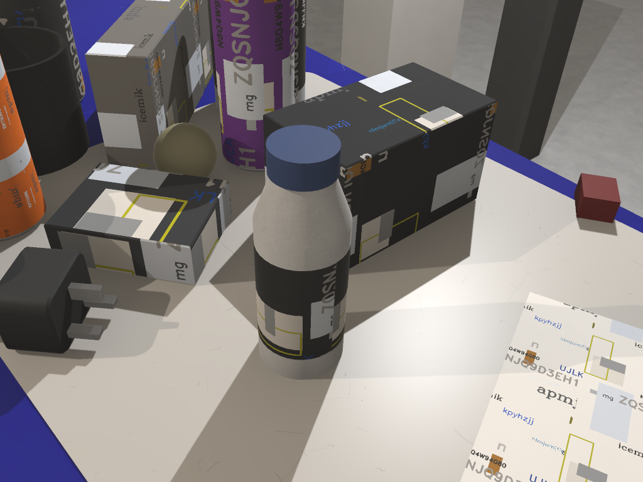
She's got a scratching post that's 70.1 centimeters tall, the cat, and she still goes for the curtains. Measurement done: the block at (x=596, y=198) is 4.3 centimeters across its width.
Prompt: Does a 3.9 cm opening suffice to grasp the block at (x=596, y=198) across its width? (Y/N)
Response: N

